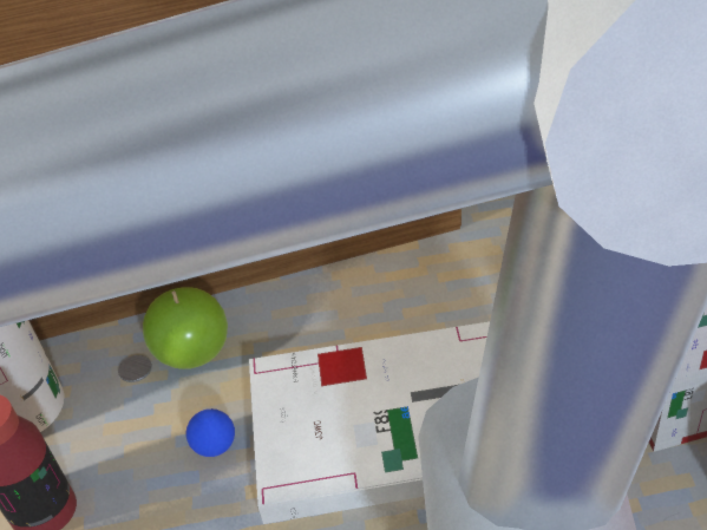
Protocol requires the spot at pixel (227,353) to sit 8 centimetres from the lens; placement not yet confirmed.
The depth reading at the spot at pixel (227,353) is 75 centimetres.
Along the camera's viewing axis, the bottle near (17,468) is 61 centimetres out.
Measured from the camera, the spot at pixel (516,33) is 27 centimetres away.
